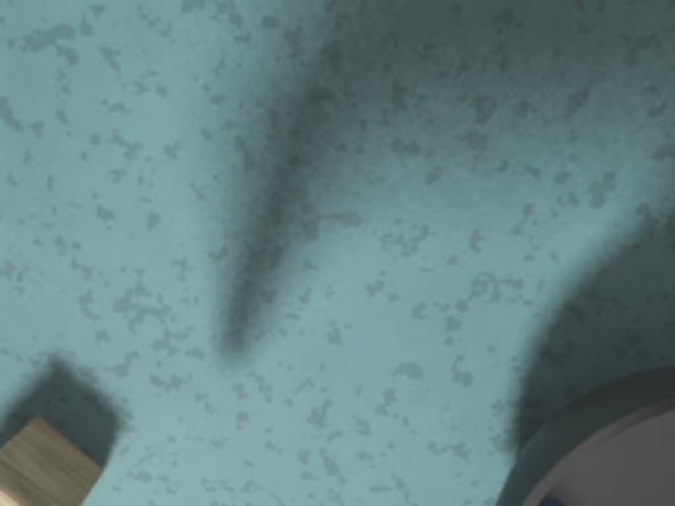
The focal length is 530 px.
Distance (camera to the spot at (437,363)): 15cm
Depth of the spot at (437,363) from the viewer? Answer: 15cm.
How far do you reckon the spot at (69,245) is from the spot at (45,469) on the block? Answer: I get 6.2cm.
